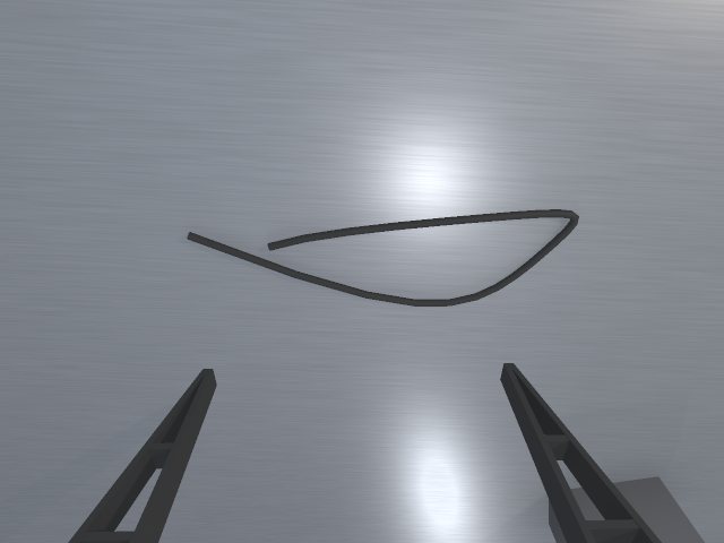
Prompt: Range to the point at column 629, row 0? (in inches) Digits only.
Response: 6.6

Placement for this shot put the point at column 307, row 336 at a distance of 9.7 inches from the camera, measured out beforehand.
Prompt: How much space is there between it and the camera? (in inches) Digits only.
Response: 9.7

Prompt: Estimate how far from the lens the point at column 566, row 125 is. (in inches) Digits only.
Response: 7.5

